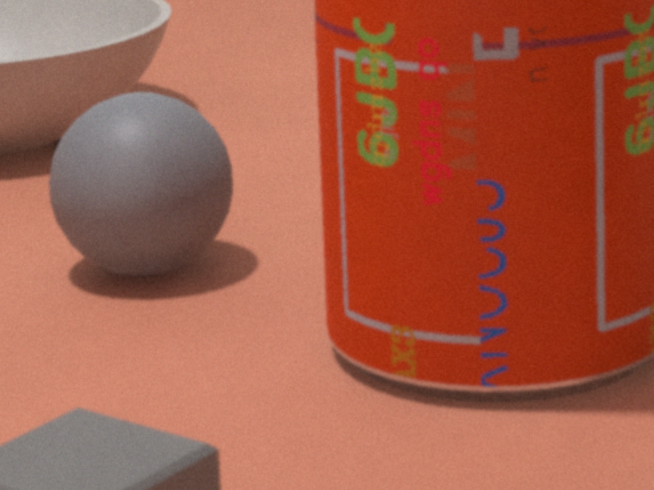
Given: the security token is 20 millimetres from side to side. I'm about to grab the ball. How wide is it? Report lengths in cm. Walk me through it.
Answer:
Depth: about 48.3 cm
Opposite edges: (49, 183), (232, 183)
Apparent size = 232 - 49 = 183 px
Focal length: about 2090 px
True size = depth * apparent size / focal length = 48.3 * 183 / 2090 = 4.2 cm
